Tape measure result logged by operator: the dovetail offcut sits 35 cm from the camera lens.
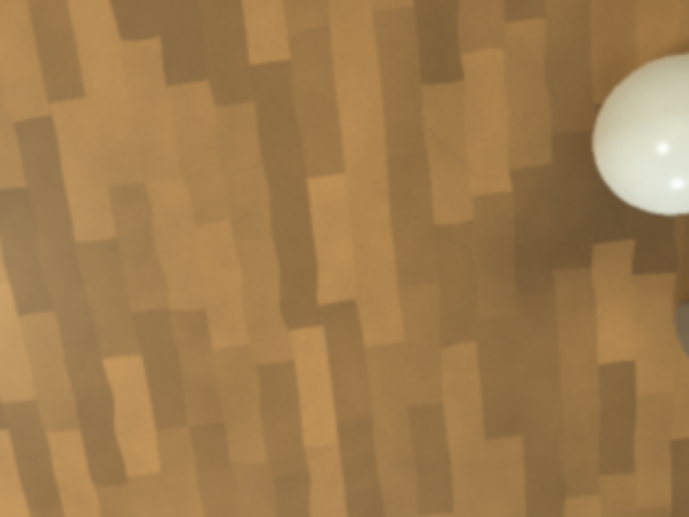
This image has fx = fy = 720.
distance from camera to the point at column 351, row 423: 23 cm
